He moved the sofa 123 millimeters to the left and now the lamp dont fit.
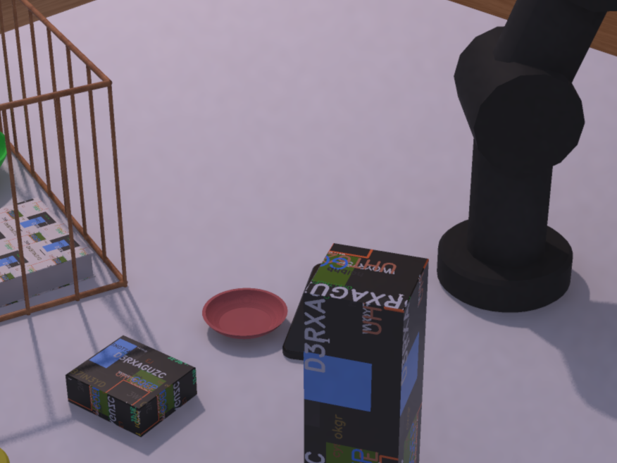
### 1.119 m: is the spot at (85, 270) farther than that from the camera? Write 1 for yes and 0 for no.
1

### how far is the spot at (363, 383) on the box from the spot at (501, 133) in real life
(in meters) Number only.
0.319

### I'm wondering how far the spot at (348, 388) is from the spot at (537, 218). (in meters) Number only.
0.361

